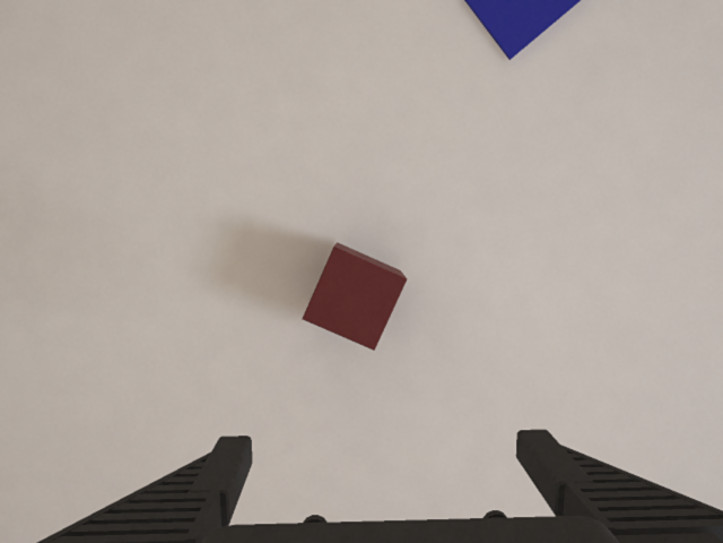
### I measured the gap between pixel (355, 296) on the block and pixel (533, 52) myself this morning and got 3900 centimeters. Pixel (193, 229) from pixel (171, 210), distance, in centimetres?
1.5 centimeters.

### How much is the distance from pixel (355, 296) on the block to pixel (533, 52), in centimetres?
3900 centimeters can't be right. It looks like about 15.3 centimeters.

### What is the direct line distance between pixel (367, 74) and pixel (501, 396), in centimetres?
18.4 centimeters.

